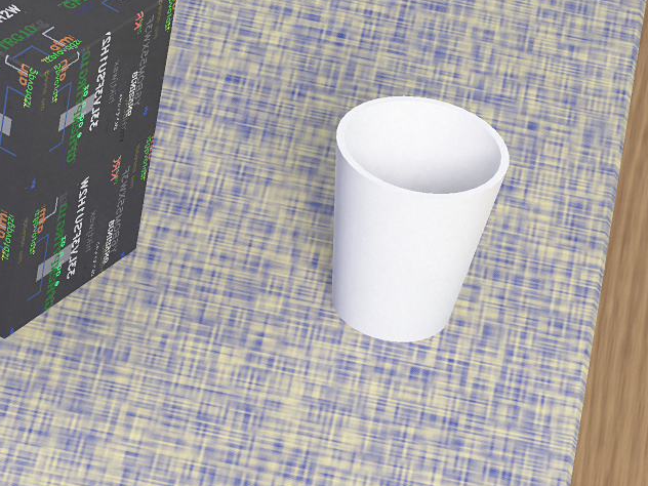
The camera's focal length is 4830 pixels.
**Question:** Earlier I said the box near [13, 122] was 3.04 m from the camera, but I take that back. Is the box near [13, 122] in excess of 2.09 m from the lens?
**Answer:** no

